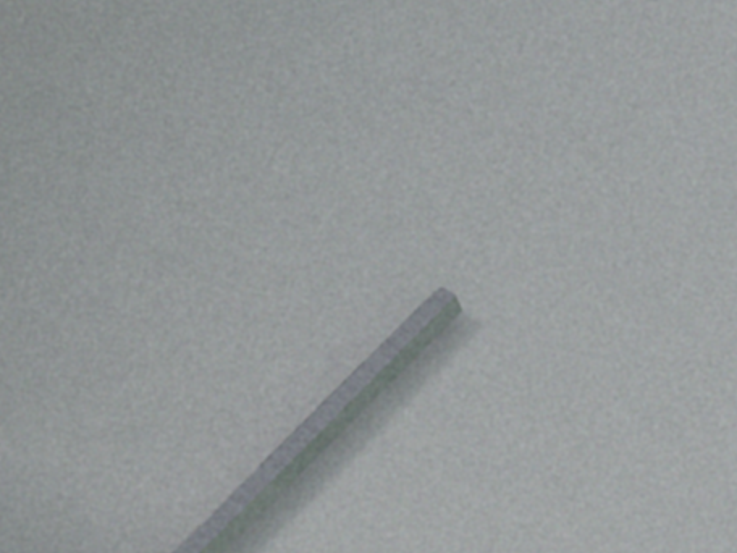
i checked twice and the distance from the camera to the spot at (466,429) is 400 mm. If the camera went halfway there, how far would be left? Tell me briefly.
That comes to 200 mm.
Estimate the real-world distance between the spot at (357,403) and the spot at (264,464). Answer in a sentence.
The vector from the spot at (357,403) to the spot at (264,464) has a length of 18 mm.
